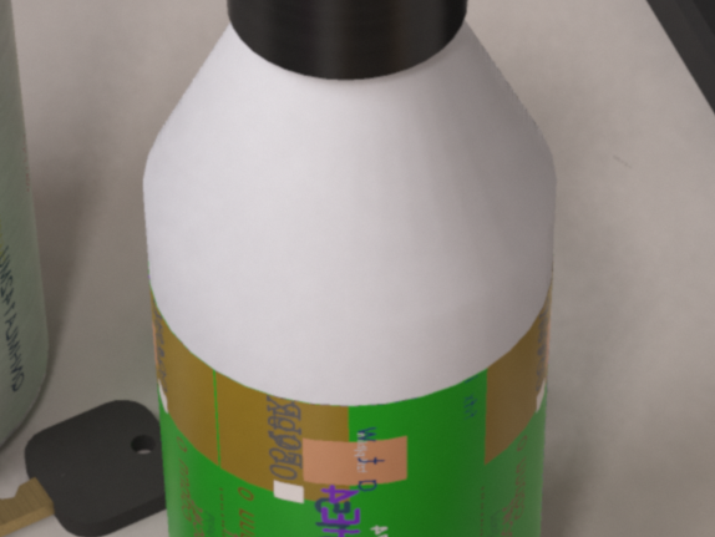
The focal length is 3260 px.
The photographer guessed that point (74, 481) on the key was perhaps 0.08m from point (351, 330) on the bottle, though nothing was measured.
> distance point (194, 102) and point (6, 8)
About 0.07m.
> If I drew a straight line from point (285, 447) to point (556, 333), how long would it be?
About 0.13m.
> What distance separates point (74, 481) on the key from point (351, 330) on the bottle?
About 0.12m.
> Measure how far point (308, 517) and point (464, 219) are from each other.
About 0.05m.
